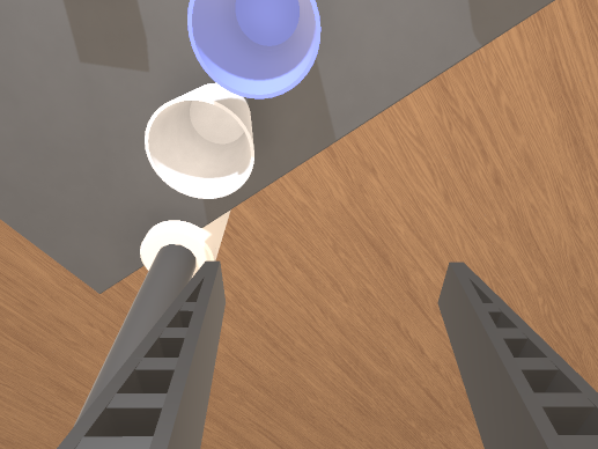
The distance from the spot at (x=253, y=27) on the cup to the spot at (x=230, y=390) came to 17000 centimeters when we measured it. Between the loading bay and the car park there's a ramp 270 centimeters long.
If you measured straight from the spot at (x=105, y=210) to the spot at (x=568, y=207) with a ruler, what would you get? 156.6 centimeters
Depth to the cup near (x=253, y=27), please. 38.3 centimeters
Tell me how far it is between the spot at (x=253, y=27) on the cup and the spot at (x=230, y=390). I think there's been a mix-up: it looks like 206.5 centimeters, not 17000 centimeters.
